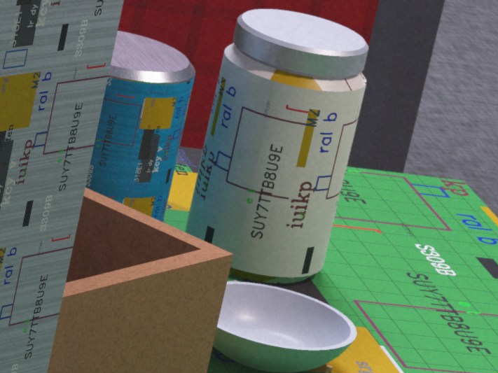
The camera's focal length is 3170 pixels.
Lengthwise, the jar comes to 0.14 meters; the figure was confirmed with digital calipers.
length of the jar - 0.14 meters
